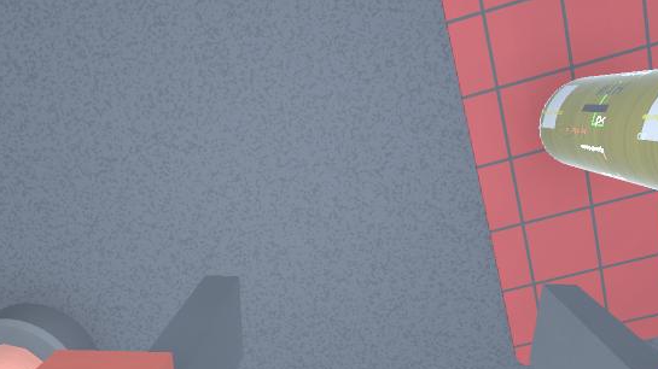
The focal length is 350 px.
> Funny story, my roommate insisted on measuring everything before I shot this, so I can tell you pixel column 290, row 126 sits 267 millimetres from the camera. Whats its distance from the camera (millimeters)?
Using the given value, 267 millimetres.
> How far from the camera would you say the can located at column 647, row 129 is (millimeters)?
That's 157 millimetres.
